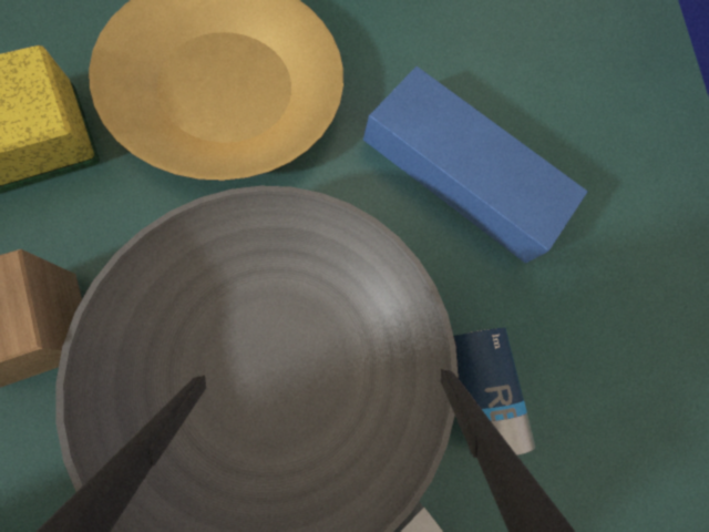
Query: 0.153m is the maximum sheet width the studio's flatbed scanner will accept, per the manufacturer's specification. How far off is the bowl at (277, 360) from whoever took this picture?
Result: 0.22m
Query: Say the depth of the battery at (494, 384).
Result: 0.202m
